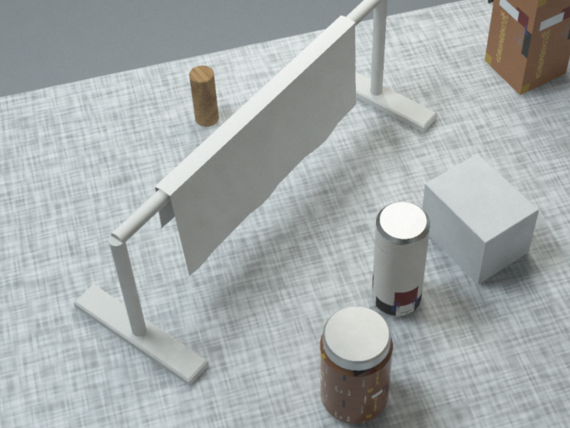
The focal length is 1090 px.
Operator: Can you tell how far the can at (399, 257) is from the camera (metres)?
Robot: 1.057 m
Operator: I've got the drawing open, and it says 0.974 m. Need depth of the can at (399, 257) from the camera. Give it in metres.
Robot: 0.974 m
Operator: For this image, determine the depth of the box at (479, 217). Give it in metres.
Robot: 1.037 m
